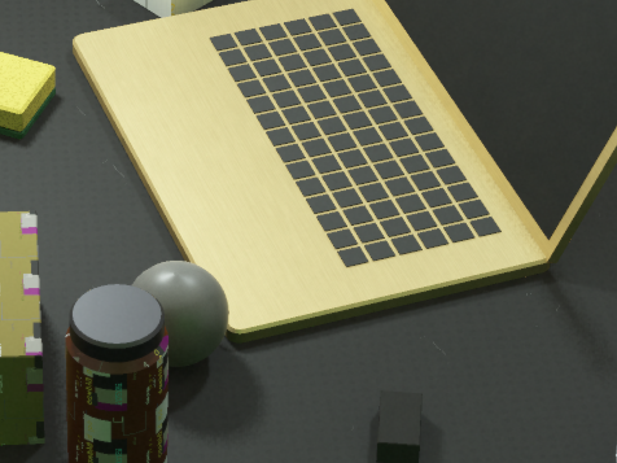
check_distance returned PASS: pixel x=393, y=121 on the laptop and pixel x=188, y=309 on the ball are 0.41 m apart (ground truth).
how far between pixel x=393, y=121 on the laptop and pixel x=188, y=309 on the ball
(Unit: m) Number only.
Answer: 0.41
